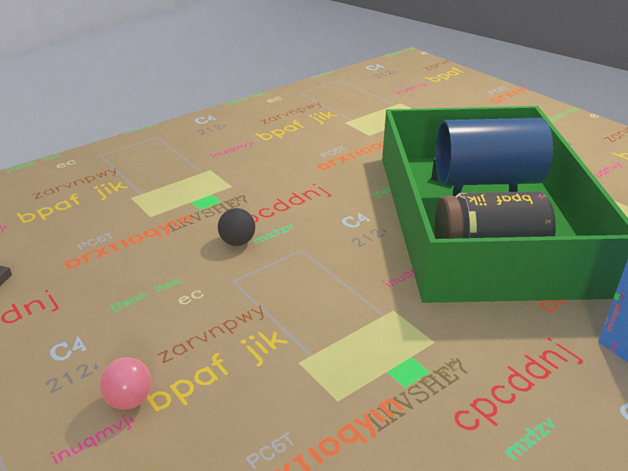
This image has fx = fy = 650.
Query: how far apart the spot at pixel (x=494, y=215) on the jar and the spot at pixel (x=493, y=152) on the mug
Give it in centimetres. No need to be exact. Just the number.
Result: 9
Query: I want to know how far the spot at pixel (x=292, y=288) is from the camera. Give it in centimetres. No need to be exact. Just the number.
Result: 68
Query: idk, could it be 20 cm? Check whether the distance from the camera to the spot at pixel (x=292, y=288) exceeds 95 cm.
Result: no
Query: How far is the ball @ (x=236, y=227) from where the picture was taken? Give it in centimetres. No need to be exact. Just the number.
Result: 71
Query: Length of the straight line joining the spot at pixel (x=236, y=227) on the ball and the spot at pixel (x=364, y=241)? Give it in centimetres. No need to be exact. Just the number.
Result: 15
